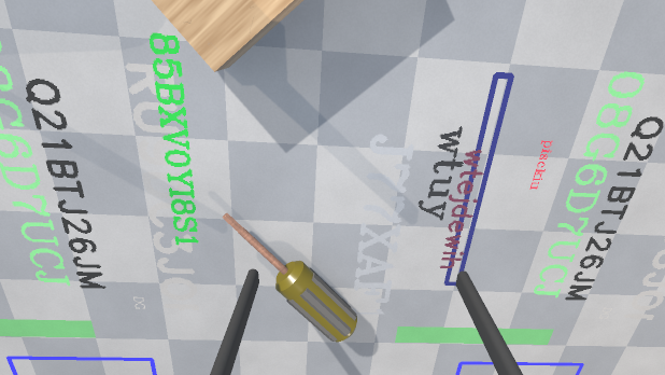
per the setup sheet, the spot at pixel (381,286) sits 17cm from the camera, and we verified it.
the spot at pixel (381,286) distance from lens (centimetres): 17
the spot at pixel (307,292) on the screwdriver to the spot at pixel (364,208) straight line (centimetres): 4
